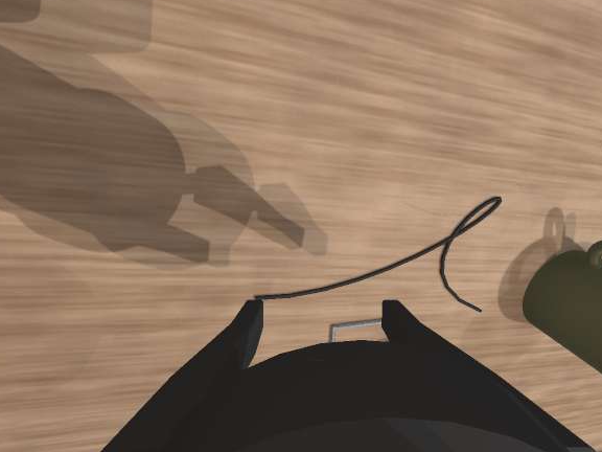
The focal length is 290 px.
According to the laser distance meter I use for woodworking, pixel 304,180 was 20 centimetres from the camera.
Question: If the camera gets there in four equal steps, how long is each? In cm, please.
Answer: Going by the figure you gave, it's 5 centimetres.

